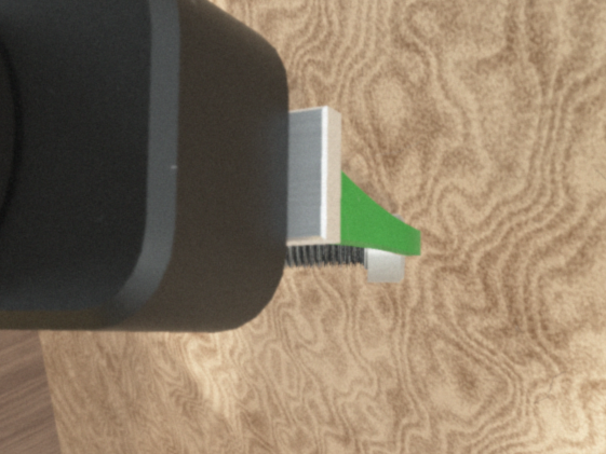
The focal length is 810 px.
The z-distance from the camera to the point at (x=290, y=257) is 21.8 cm.
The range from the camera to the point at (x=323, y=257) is 21.8 cm.
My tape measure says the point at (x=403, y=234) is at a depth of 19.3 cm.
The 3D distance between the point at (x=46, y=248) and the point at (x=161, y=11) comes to 3.2 cm.
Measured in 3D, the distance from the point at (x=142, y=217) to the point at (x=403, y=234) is 10.8 cm.
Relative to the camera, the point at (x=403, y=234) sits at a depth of 19.3 cm.
